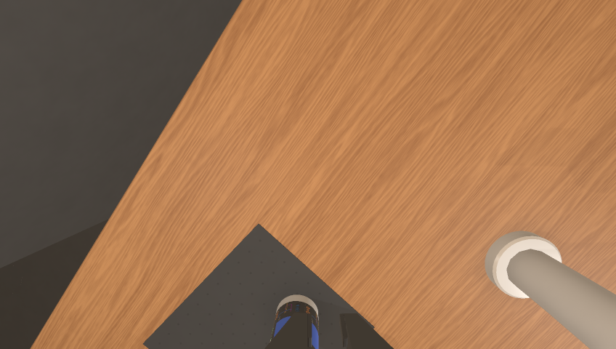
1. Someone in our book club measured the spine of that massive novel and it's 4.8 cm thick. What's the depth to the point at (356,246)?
39.9 cm
